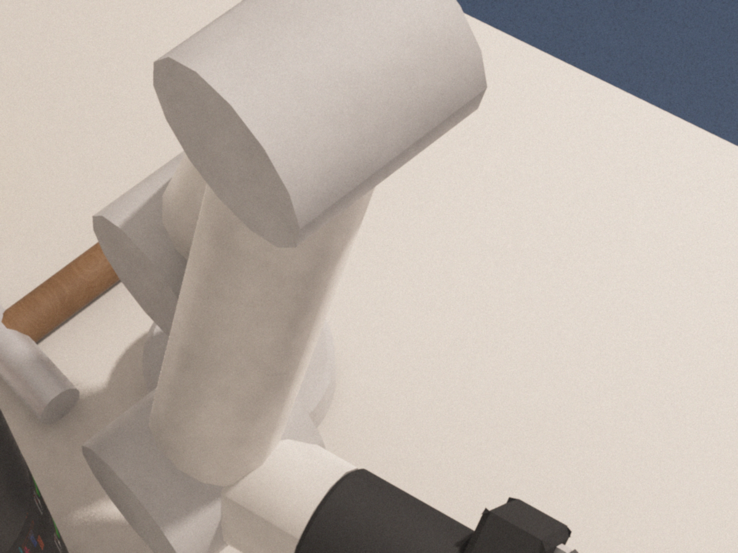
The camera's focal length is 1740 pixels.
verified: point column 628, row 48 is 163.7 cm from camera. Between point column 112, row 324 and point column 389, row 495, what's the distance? Around 21.1 cm.
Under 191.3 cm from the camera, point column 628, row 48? Yes.
